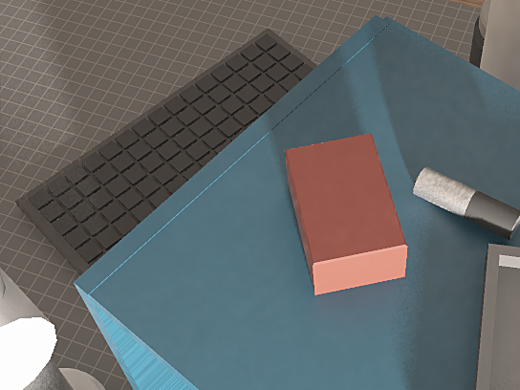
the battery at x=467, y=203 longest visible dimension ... 51 millimeters
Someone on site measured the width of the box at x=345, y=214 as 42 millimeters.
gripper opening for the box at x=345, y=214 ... 42 millimeters
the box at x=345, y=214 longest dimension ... 68 millimeters
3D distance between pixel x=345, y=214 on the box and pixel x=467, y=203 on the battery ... 59 millimeters
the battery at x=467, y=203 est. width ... 14 millimeters
